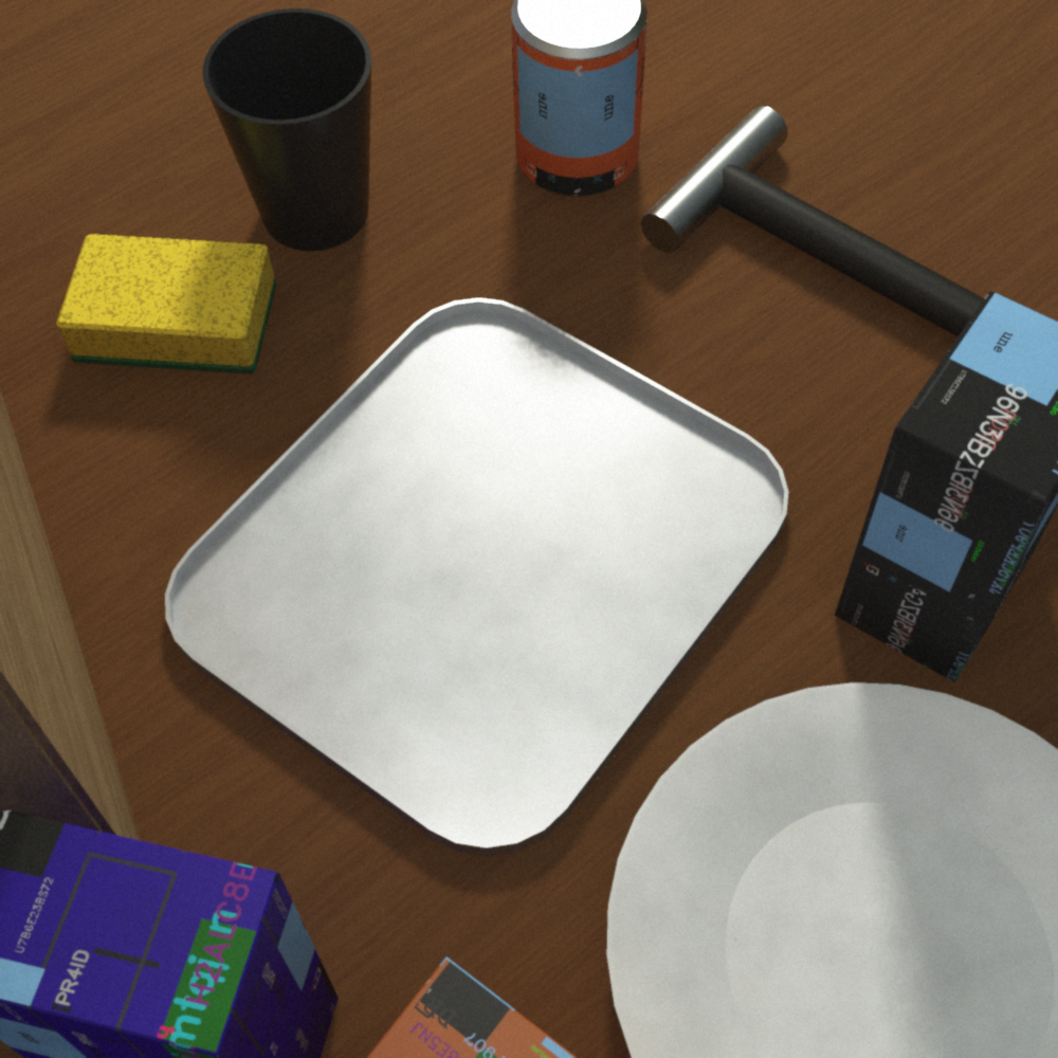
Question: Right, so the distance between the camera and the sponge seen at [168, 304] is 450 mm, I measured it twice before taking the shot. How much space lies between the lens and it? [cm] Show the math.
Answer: Depth ≈ 45.0 cm (from the question)
Answer: 45.0 cm
